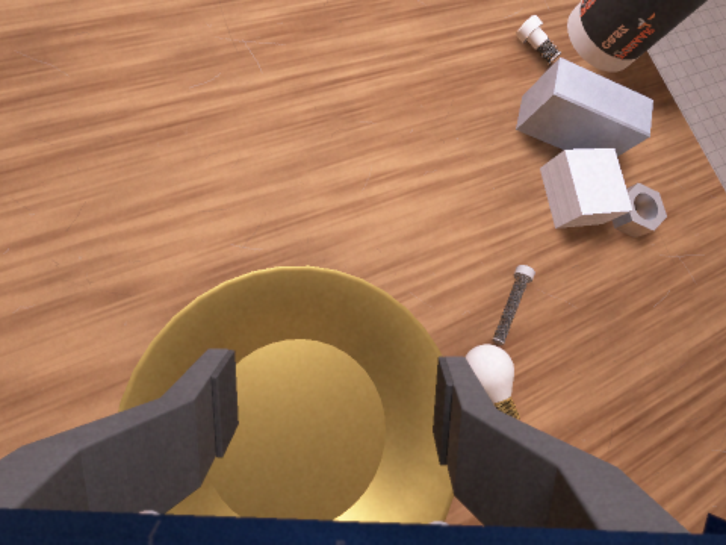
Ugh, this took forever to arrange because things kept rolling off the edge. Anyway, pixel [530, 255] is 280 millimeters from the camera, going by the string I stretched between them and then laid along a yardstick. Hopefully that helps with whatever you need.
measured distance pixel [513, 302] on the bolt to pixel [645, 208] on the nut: 123 millimeters
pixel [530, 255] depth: 280 millimeters
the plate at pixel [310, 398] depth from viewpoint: 225 millimeters
